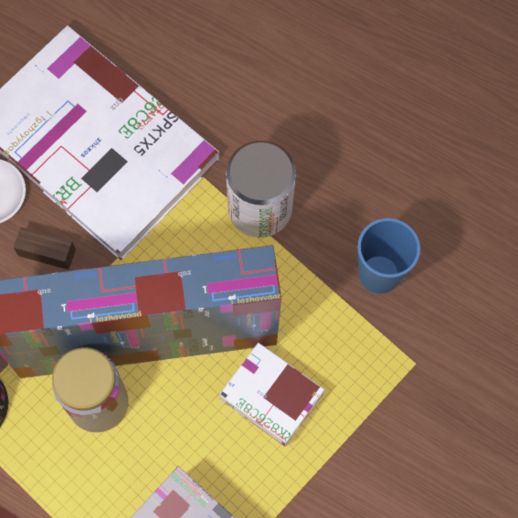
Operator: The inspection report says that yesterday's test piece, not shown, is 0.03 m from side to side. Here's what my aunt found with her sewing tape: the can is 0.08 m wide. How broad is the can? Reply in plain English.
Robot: The span of the can from edge to edge is 0.08 m.
